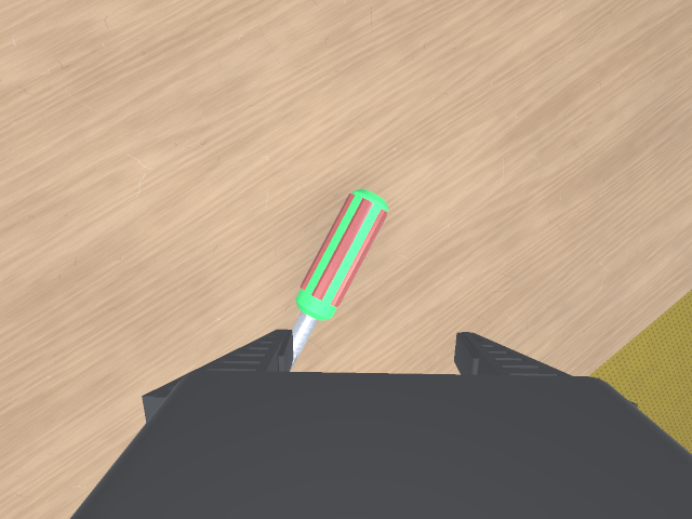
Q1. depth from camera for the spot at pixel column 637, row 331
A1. Estimated at 25.4 cm.

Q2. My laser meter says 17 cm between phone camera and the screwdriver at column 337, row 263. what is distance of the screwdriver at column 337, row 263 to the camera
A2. You said it's 17 cm.

